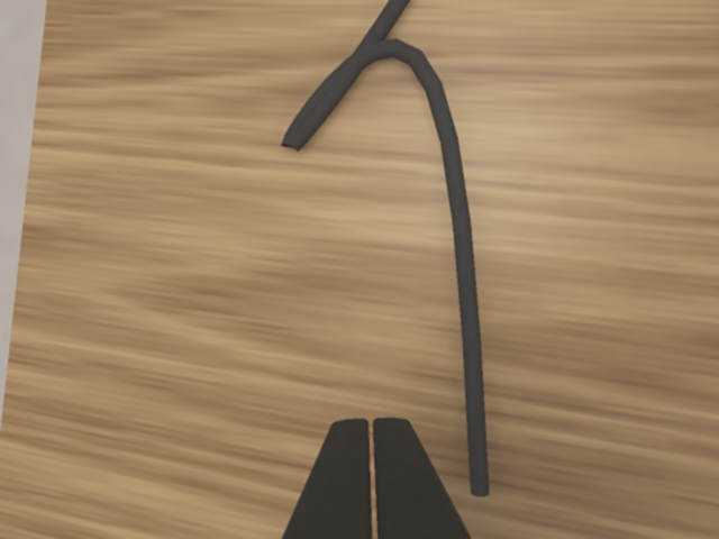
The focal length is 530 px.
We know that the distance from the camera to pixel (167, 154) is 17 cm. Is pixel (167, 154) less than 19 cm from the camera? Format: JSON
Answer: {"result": true}
